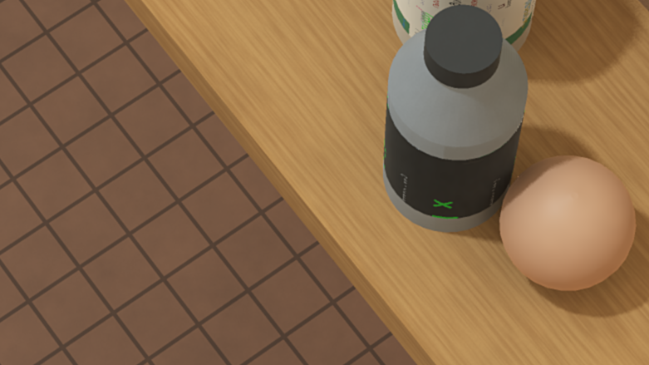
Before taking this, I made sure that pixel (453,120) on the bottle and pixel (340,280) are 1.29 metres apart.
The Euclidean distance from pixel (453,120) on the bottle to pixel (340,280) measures 1.29 metres.
